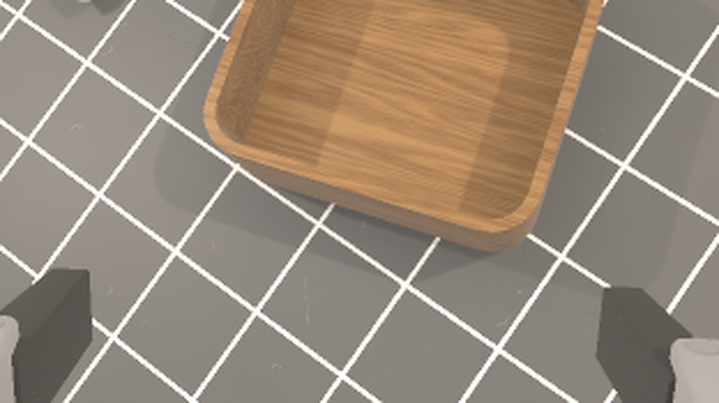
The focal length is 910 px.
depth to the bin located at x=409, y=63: 47.8 cm
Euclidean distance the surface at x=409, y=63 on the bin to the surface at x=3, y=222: 23.8 cm
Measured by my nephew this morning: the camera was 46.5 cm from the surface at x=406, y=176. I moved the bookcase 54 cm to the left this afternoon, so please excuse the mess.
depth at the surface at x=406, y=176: 46.5 cm
